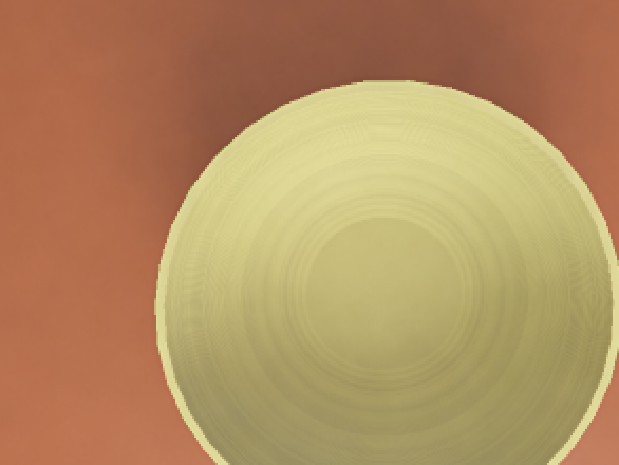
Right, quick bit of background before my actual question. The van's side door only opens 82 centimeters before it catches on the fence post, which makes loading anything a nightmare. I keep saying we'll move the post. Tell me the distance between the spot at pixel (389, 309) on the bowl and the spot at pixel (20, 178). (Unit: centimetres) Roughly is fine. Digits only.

16

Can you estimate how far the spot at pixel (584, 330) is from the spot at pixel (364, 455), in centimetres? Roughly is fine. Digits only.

10

